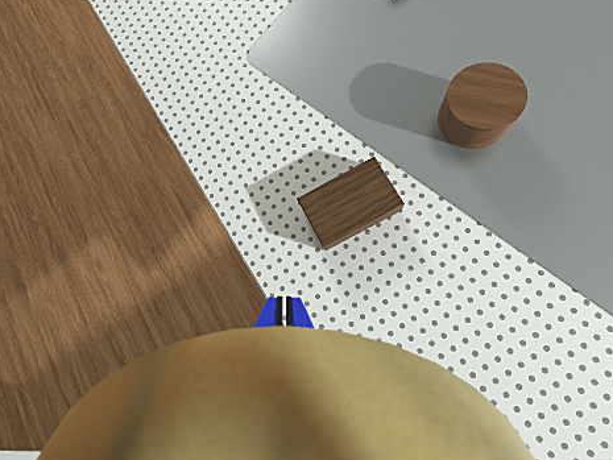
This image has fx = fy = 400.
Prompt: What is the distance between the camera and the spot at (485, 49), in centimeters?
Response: Measured from the camera, the spot at (485, 49) is 31.4 centimeters away.

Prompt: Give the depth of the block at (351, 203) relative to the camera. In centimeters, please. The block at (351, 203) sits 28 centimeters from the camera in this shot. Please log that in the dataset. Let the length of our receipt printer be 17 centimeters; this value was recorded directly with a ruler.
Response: In camera coordinates, the block at (351, 203) has a depth of 28 centimeters.

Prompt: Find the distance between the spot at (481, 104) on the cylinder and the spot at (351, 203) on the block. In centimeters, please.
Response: Measured point to point, the spot at (481, 104) on the cylinder and the spot at (351, 203) on the block are 10.7 centimeters apart.

